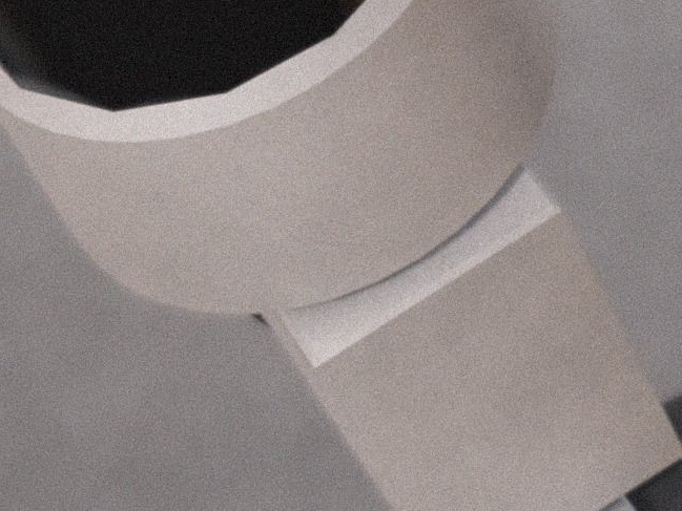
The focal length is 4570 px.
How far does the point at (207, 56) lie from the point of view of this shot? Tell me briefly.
The depth is 550 mm.

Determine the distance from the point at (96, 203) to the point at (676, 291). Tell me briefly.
I get 2829 mm.

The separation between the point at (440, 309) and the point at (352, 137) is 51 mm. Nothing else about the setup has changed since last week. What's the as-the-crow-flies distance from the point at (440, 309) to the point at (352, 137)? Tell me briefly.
51 mm, going by the figure you gave.

